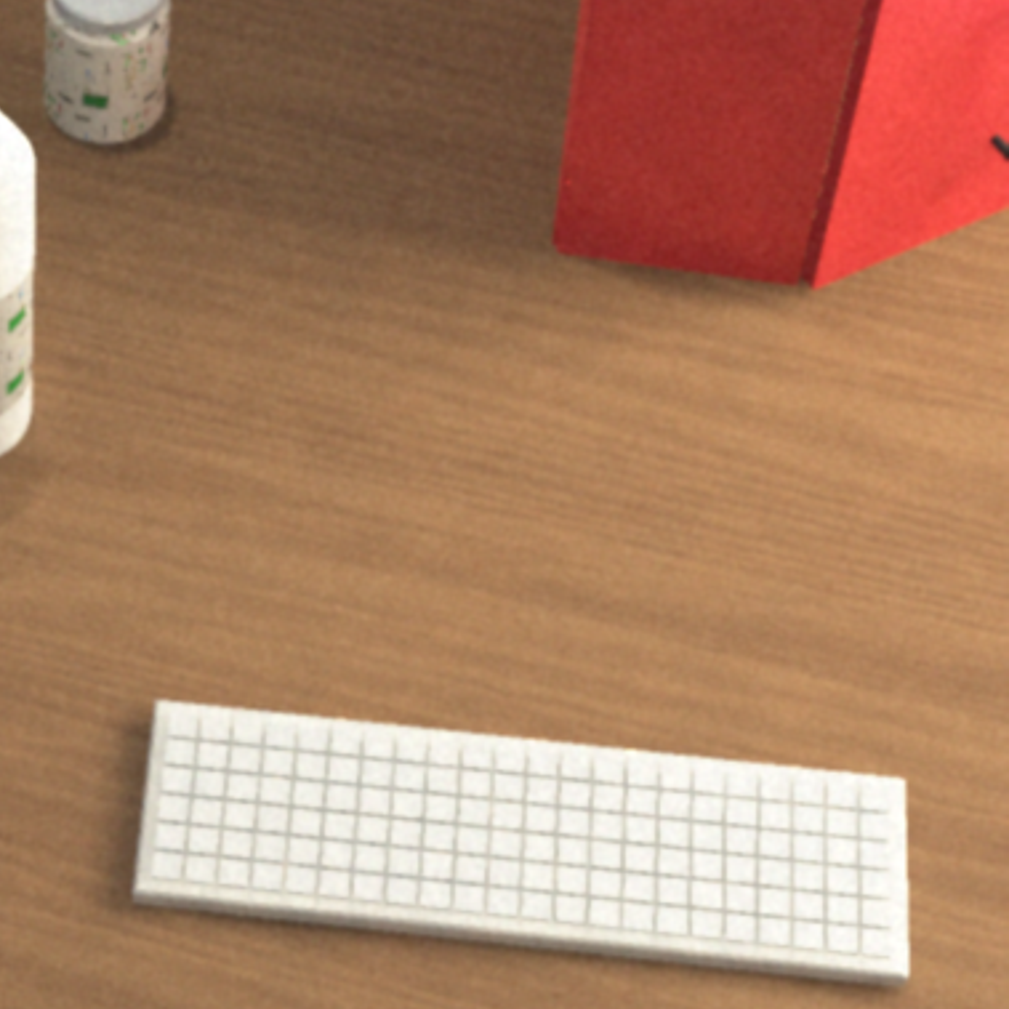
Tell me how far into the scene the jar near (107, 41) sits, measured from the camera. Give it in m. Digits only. 2.65
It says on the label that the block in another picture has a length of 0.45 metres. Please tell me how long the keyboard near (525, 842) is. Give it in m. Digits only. 0.43
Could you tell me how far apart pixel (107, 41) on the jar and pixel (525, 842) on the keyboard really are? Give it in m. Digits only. 0.59
